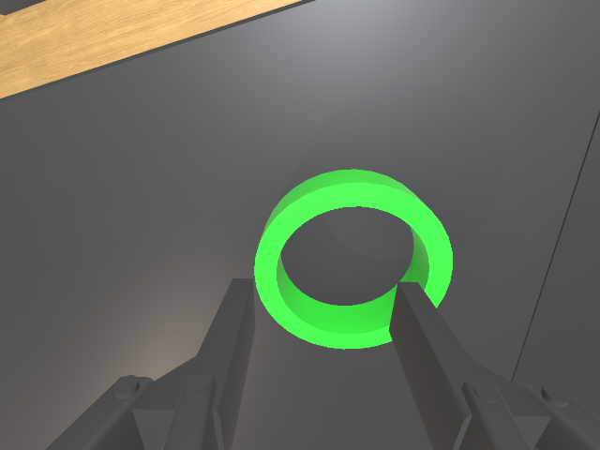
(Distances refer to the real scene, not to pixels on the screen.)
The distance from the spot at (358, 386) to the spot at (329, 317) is 8 centimeters.
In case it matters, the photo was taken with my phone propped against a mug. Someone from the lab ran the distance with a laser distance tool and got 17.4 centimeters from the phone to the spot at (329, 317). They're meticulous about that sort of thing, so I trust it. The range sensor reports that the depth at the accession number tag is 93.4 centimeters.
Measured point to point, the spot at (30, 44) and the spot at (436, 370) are 121.3 centimeters apart.
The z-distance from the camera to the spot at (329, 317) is 17.4 centimeters.
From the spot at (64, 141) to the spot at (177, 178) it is 5.8 centimeters.
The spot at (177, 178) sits 15.4 centimeters from the camera.
